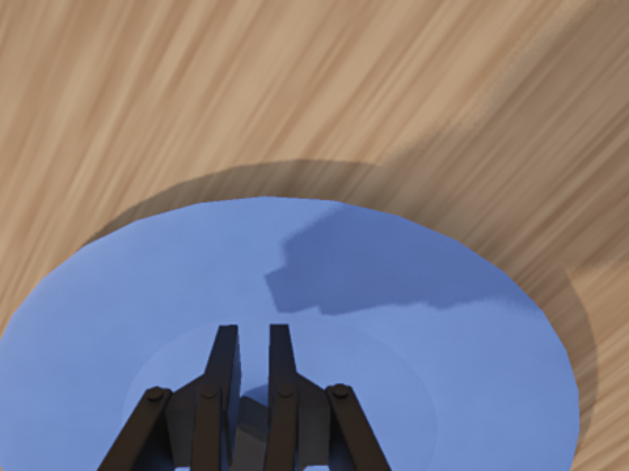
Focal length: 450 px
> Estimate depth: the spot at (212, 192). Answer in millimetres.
164
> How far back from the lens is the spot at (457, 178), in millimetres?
167
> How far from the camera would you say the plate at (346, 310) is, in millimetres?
181
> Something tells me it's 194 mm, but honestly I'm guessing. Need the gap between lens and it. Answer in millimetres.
181
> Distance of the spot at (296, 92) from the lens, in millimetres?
151
